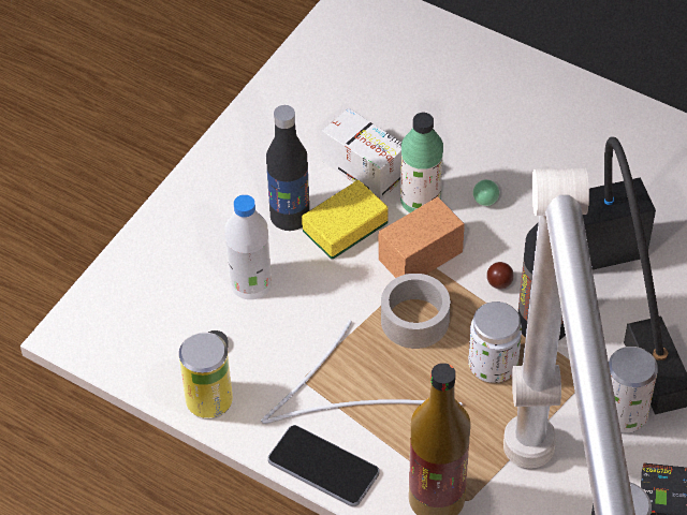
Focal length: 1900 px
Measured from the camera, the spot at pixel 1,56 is 4 metres away.
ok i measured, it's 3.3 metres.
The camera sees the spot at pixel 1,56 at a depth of 3.3 metres.
